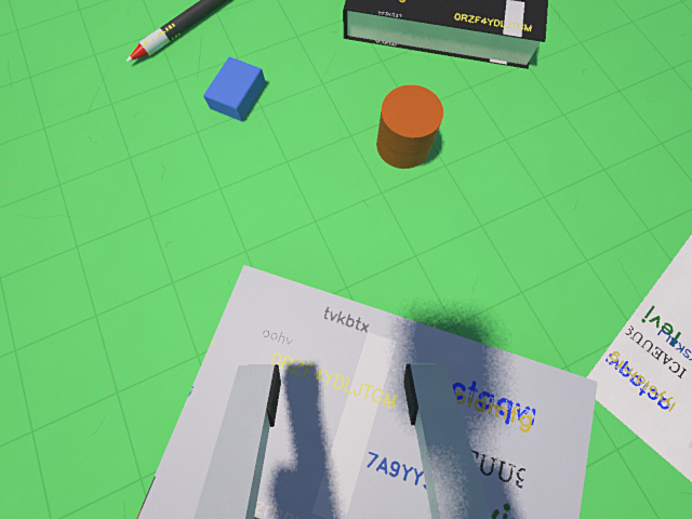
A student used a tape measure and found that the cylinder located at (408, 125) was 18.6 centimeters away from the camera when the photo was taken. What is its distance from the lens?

18.6 centimeters

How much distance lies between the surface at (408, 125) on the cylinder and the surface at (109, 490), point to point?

About 22.8 centimeters

